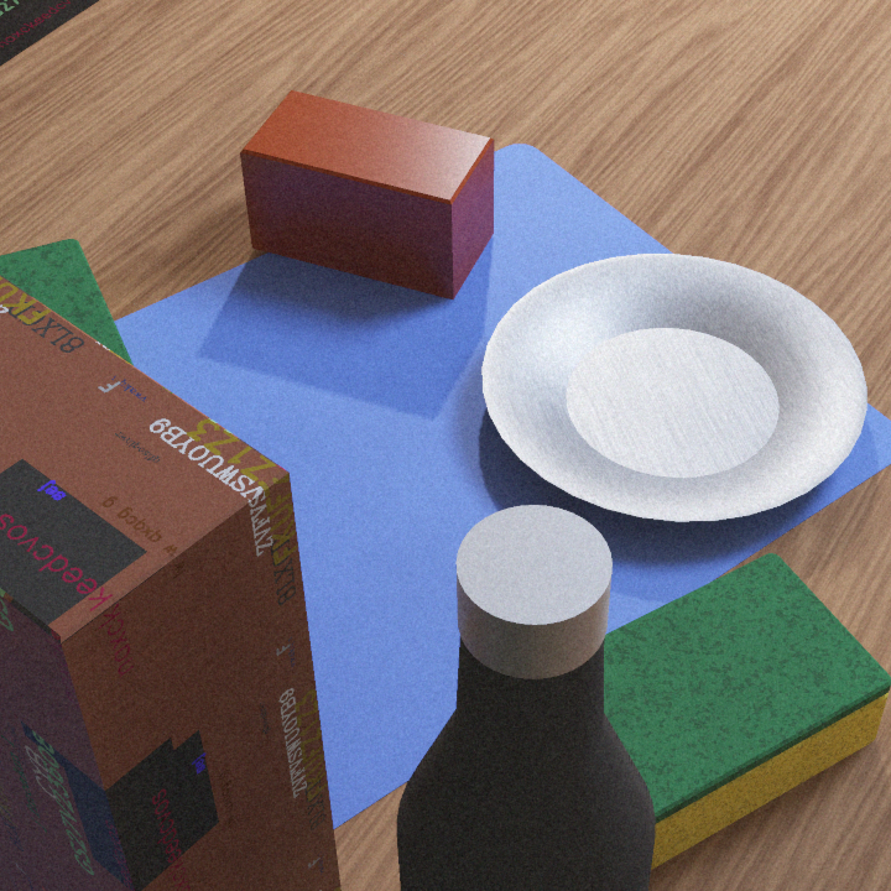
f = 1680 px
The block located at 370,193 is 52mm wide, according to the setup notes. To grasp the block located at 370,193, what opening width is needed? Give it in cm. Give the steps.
Real size = 5.2 cm, as given
So the width is 5.2 cm.
